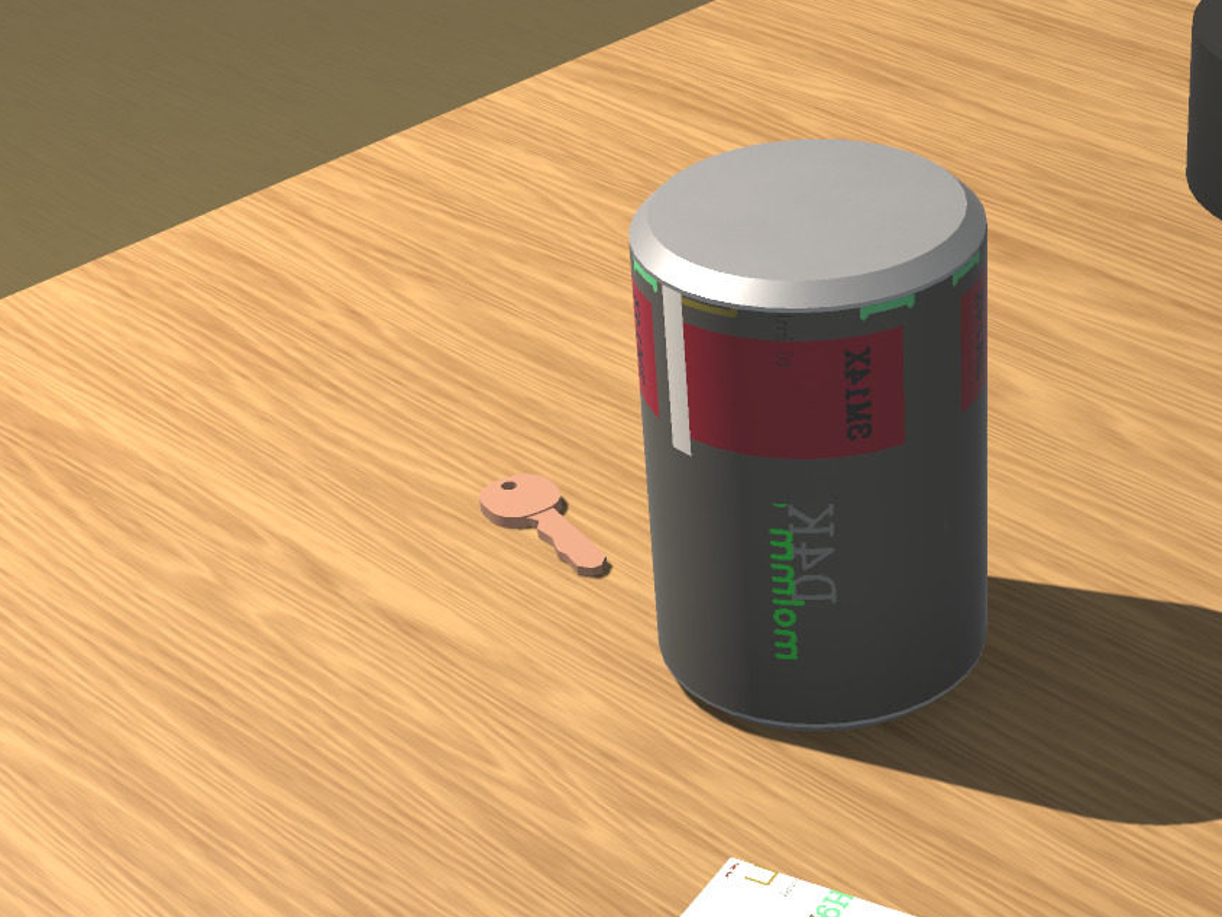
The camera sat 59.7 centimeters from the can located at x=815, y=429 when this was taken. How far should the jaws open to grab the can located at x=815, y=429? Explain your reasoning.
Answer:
Depth ≈ 59.7 cm (given)
Edge pixels: (643, 435), (986, 435)
Span in the image = 986 - 643 = 343 px
Focal length ≈ 2840 px
Real span = depth · span in the image / focal length = 59.7 · 343 / 2840 = 7.2 cm
